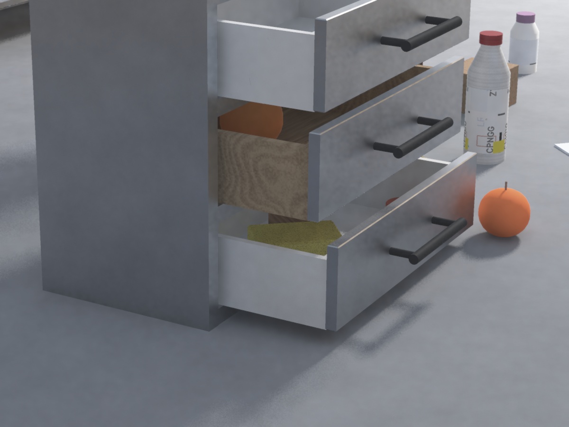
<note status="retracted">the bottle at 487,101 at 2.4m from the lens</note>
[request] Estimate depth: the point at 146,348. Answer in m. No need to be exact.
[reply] 1.5m
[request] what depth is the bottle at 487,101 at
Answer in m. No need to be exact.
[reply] 2m
